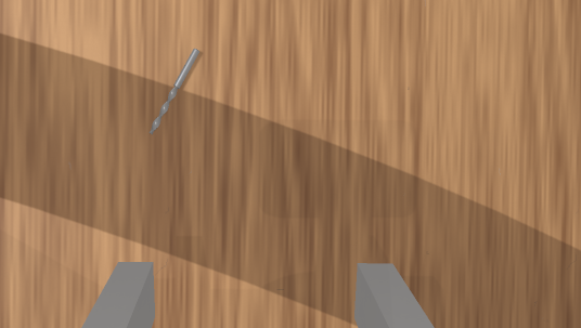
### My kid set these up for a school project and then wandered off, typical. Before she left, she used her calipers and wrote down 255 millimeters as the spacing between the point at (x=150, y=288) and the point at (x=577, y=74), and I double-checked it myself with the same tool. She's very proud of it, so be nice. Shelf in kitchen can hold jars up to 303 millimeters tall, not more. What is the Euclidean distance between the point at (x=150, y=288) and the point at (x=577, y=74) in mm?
255 millimeters

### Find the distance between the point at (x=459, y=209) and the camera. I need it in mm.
That's 286 millimeters.

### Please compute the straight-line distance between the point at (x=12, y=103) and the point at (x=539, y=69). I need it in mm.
257 millimeters

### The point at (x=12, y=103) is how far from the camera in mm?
The camera is 235 millimeters from the point at (x=12, y=103).

